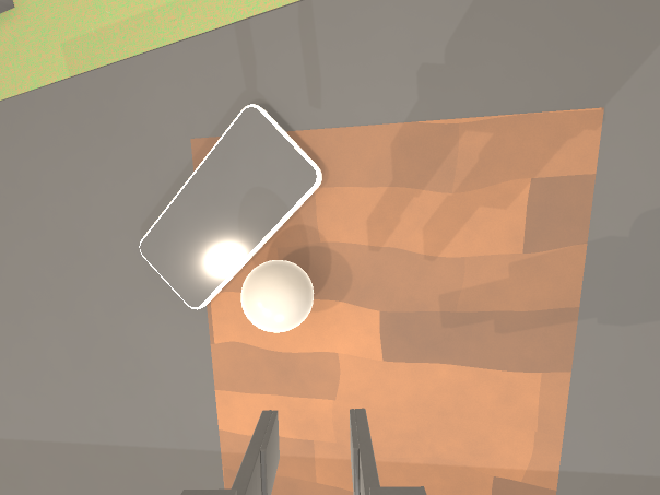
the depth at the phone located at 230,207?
About 9in
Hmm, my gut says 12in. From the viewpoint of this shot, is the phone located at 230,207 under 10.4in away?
Yes
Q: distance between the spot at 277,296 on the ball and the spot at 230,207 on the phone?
About 3.2in
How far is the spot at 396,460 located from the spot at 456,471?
About 1.7in
